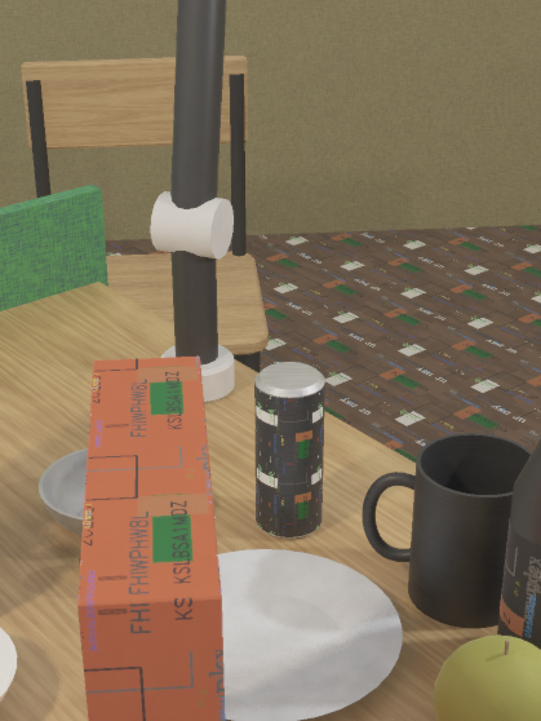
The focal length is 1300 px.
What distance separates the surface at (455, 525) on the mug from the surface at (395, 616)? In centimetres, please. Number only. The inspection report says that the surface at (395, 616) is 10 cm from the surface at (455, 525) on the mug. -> 10
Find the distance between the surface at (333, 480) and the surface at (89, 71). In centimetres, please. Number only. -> 191
